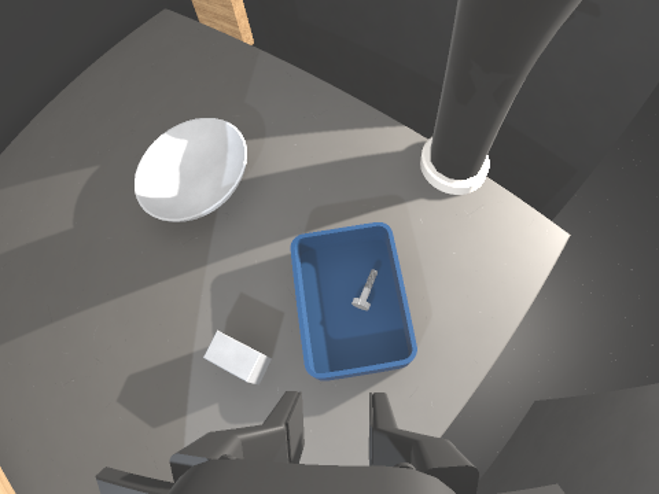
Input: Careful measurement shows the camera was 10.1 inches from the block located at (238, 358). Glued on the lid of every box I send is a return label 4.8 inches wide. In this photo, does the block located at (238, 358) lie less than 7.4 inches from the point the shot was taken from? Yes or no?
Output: No
